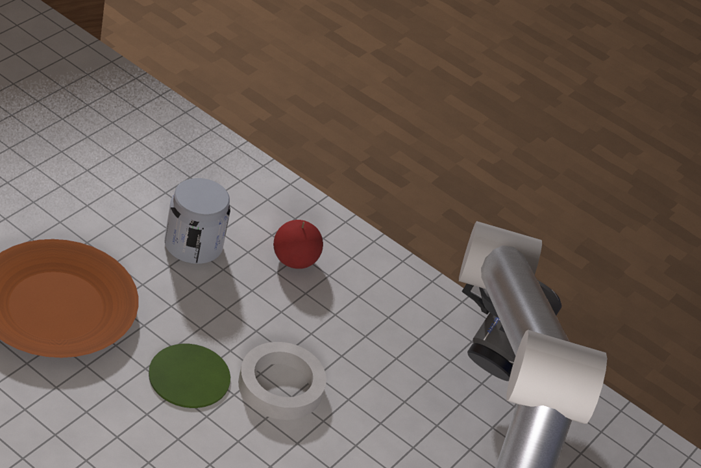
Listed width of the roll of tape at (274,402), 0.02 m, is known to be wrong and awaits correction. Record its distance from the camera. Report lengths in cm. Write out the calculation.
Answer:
Real size ≈ 10.8 cm
Opposite edges: (241, 369), (322, 392)
Size in pixels = sqrt((322 - 241)^2 + (392 - 369)^2) = 84 px
Focal length ≈ 1510 px
Depth = focal length * real size / size in pixels = 1510 * 10.8 / 84 = 194.1 cm
